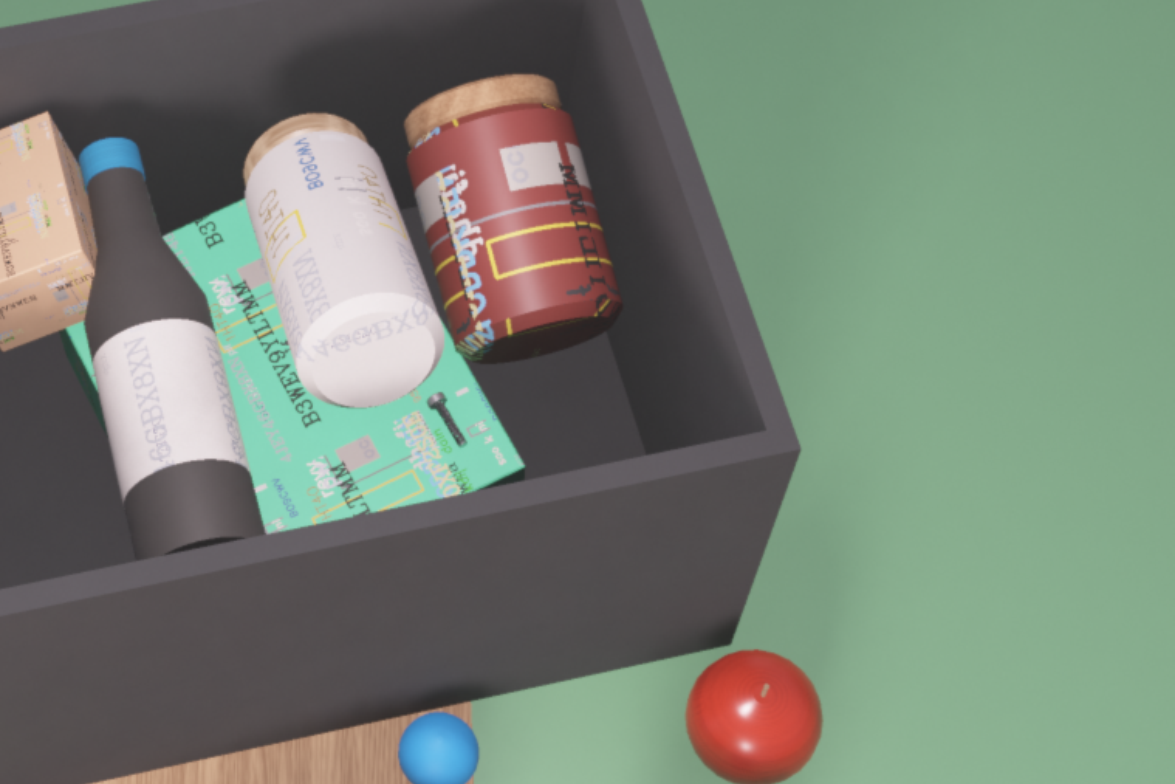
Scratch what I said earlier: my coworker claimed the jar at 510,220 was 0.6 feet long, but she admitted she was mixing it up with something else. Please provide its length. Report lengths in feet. Approximately 0.4 feet.
